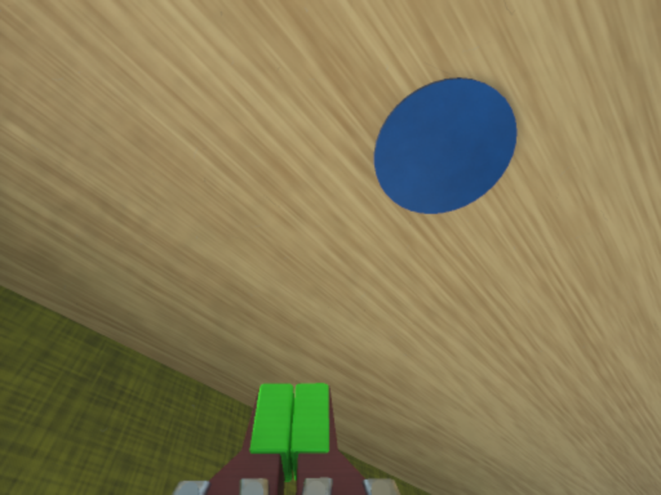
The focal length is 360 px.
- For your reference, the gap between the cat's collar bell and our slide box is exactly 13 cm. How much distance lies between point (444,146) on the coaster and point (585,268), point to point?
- They're about 20.6 cm apart.
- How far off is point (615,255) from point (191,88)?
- About 38.9 cm, straight-line.
